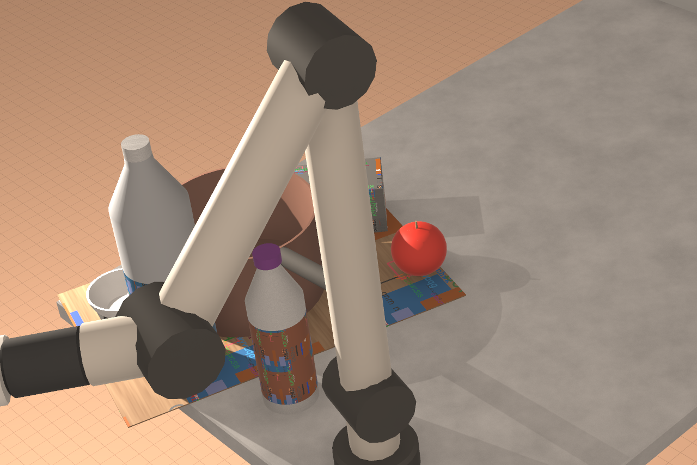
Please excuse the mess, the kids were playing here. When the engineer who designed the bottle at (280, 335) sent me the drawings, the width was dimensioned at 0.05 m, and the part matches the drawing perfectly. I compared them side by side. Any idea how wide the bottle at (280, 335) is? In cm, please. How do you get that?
True size = 5.0 cm (from the question)
No estimate is needed, so the answer is 5.0 cm.
